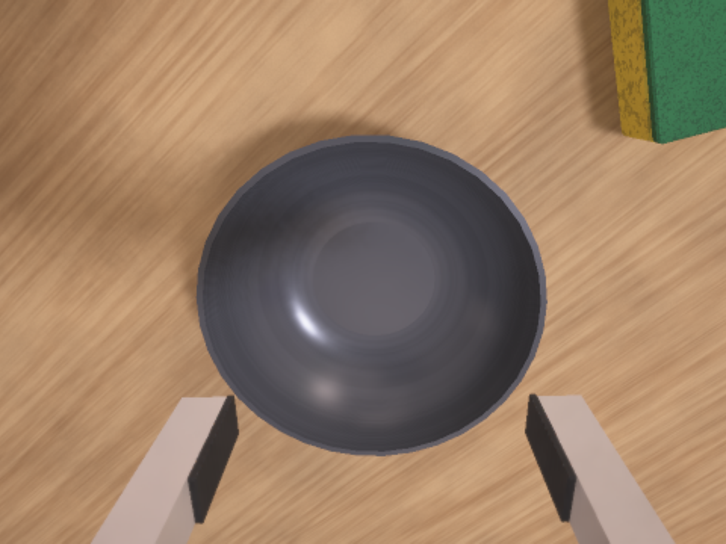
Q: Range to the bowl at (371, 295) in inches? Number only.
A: 11.4
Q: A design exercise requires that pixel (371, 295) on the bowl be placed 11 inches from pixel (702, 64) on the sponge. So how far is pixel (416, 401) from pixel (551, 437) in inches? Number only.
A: 6.7
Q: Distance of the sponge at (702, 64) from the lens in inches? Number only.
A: 8.2
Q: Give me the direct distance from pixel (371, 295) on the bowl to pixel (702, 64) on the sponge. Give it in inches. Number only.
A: 7.4
